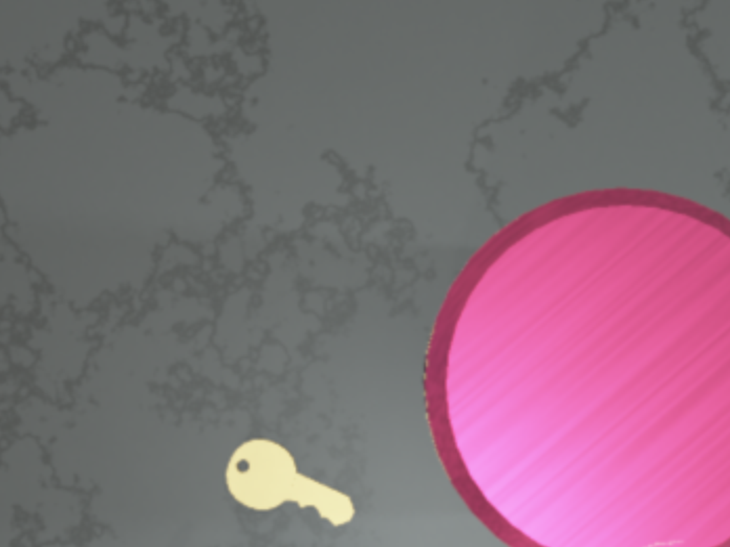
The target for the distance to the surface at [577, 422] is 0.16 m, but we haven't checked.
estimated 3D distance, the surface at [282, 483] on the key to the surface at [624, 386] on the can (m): 0.13
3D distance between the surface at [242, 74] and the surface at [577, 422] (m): 0.17
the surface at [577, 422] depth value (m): 0.19
